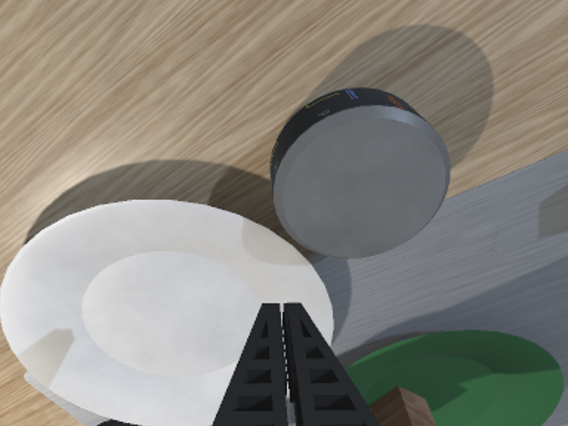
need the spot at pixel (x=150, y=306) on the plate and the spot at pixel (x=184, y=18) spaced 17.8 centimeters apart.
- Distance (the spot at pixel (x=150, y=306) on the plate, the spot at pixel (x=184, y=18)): 18.2 centimeters
